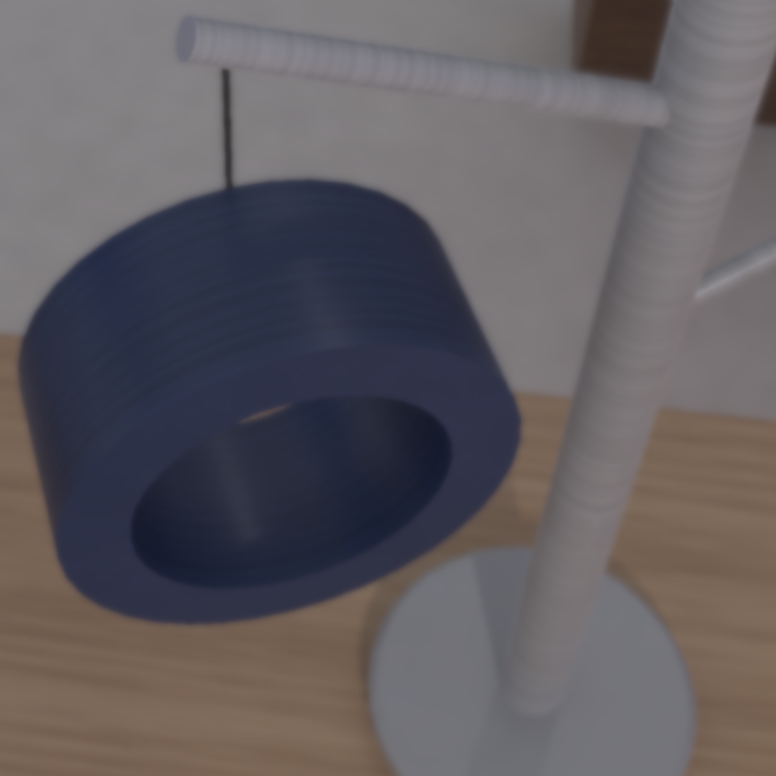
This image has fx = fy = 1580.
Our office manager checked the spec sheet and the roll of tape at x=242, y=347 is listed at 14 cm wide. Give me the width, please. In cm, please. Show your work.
Physical size ≈ 14.0 cm (from the question)
Answer: 14.0 cm
